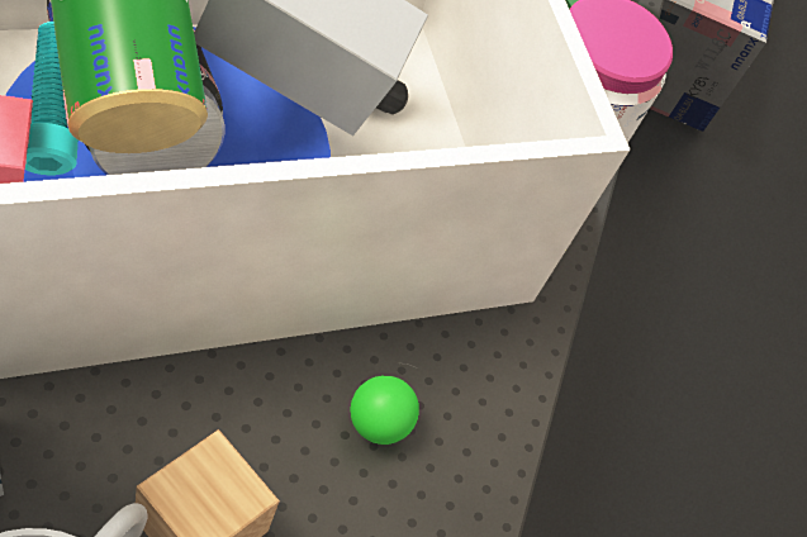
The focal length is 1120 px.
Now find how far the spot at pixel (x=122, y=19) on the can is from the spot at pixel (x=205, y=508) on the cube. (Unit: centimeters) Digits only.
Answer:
24.3
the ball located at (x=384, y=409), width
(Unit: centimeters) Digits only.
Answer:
3.8
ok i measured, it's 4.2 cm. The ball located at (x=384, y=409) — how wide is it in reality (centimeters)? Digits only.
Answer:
4.2
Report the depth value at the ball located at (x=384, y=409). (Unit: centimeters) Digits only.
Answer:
70
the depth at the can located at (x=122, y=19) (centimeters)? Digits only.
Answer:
58.8
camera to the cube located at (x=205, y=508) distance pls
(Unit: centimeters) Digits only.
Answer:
62.1
